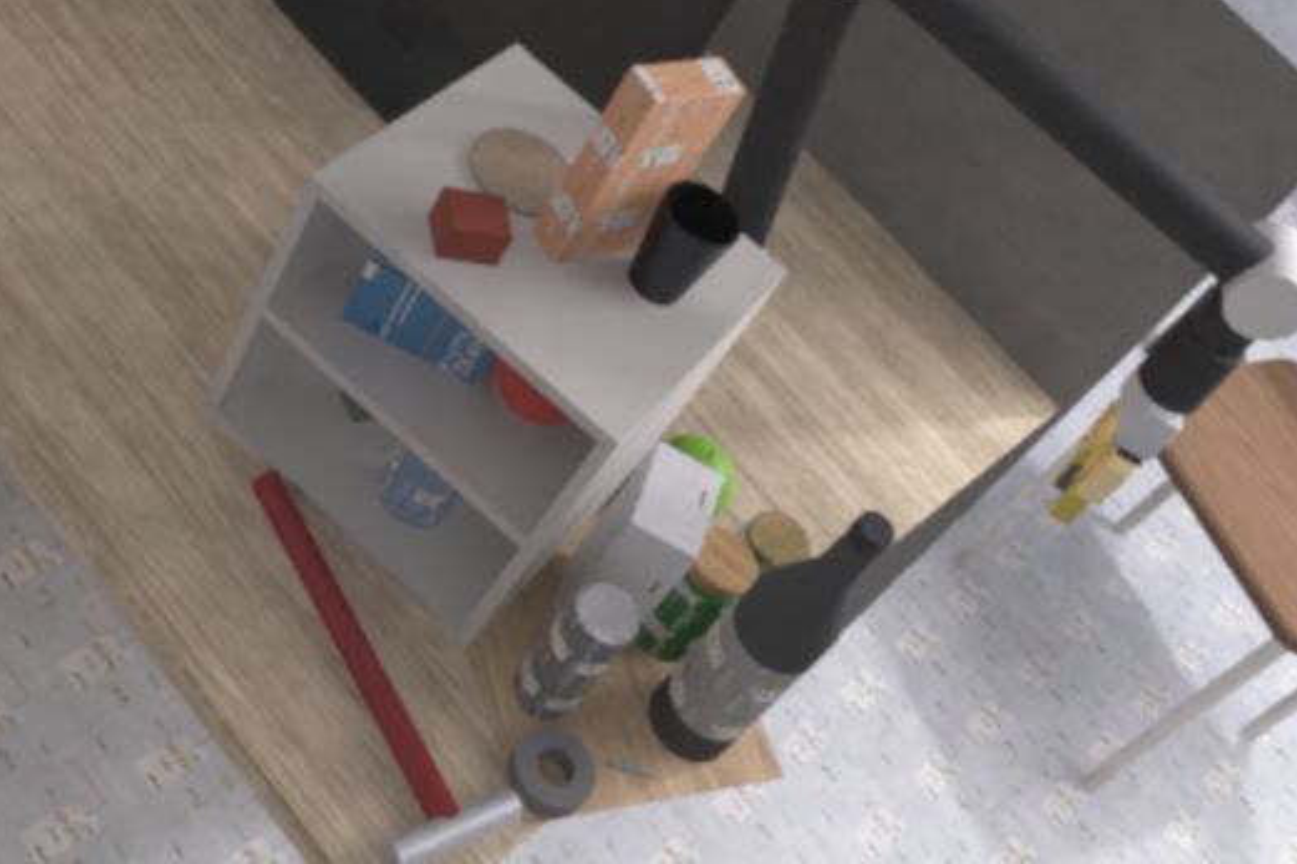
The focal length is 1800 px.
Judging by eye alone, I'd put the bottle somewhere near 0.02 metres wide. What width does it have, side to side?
0.07 metres

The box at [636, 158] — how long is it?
0.19 metres

